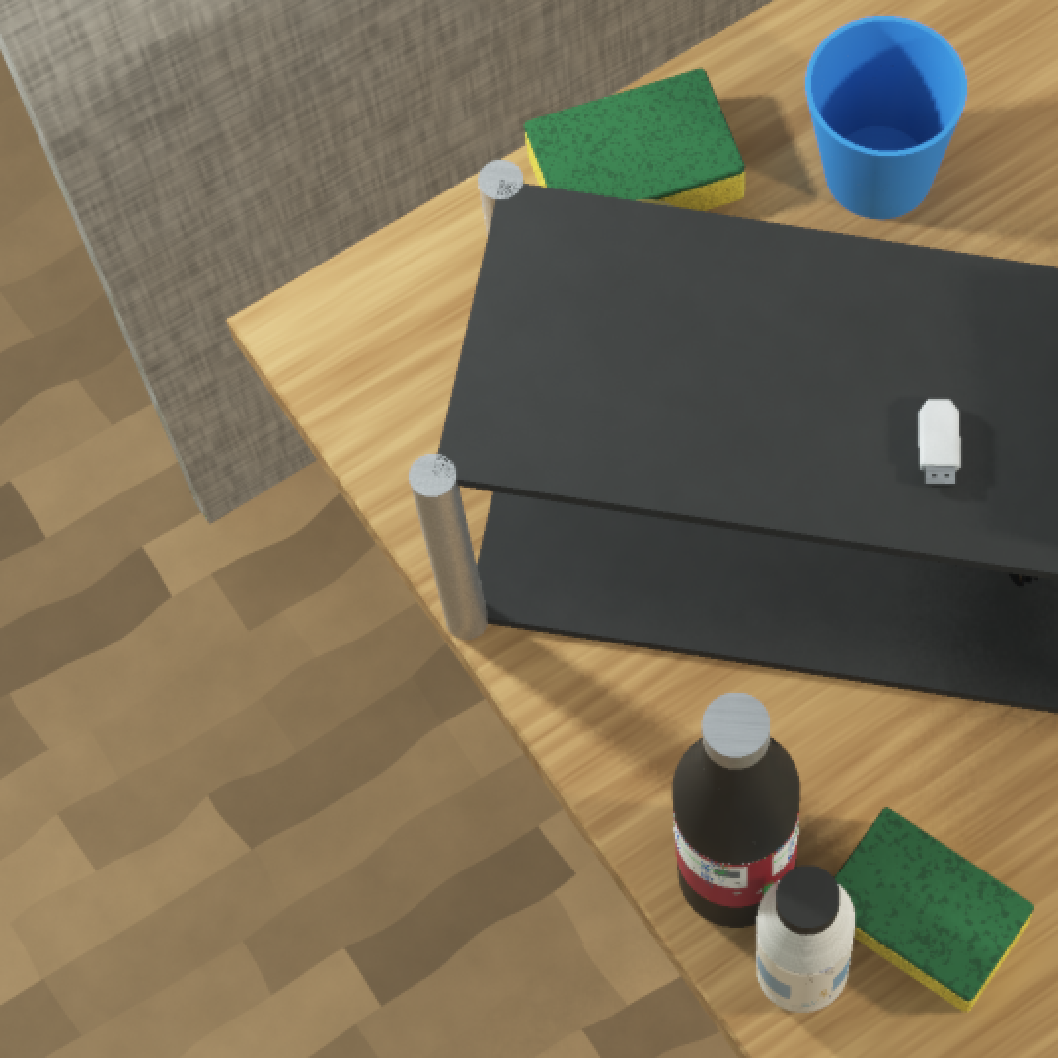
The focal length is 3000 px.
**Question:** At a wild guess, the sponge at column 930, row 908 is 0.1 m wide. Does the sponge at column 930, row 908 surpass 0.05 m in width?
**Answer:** Yes

